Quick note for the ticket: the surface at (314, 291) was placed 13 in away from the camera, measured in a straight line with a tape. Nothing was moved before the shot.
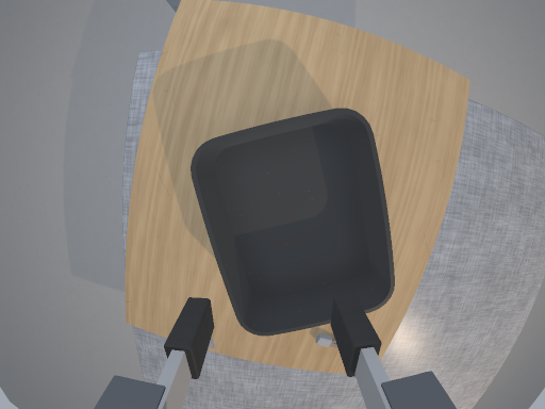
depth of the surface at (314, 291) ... 13 in.
